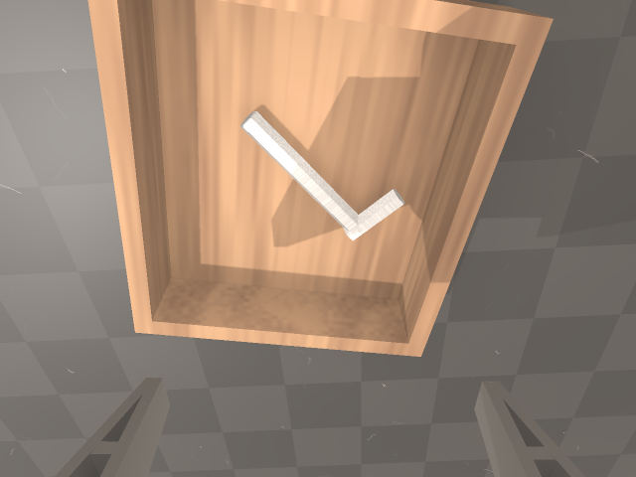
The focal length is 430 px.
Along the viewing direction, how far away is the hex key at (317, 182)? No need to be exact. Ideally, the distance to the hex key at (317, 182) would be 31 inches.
5 inches

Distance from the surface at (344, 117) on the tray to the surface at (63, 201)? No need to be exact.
4 inches

